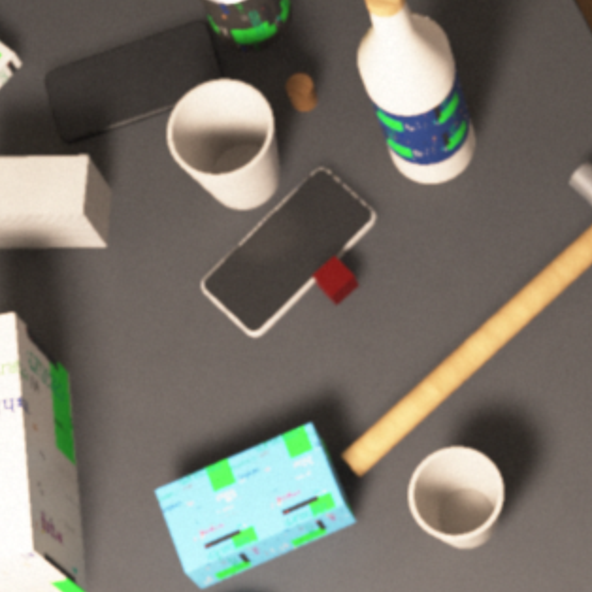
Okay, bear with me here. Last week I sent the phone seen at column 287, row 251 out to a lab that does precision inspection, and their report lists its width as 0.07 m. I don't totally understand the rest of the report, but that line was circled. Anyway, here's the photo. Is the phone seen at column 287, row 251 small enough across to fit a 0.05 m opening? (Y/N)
N
